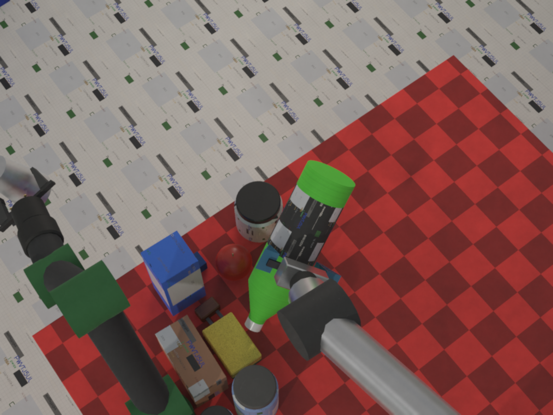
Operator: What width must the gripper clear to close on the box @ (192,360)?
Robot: 0.06 m
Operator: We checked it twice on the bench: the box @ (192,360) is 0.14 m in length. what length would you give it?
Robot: 0.14 m
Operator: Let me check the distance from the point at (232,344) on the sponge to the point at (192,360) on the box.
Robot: 0.09 m
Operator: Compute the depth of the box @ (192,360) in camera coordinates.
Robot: 1.37 m
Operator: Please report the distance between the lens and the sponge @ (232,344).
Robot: 1.44 m
